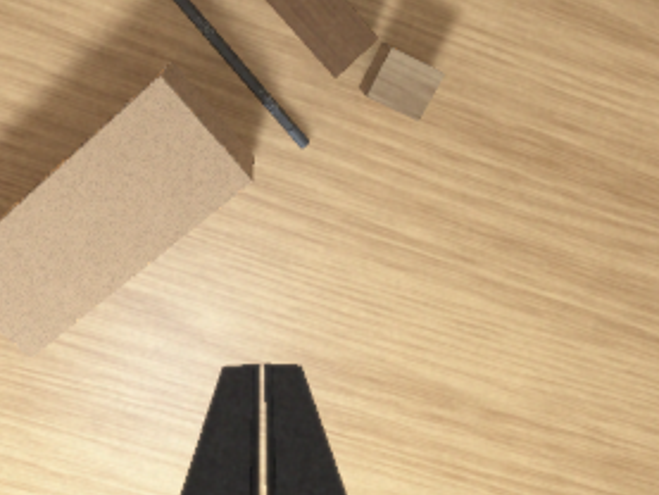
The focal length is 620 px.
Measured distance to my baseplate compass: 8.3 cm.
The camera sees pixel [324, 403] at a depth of 46 cm.
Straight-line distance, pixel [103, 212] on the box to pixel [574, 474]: 42 cm.
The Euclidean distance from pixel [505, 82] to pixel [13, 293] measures 32 cm.
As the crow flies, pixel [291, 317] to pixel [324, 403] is 8 cm.
